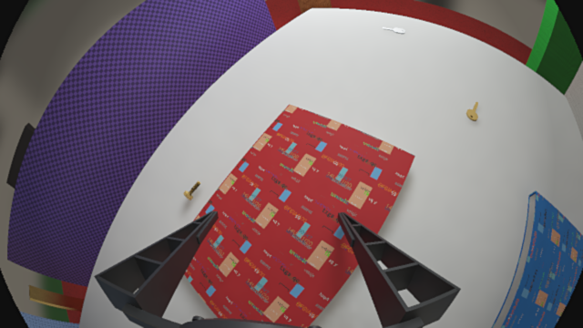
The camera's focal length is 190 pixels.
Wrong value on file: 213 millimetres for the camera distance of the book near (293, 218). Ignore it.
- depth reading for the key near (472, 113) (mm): 174
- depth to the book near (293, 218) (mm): 173
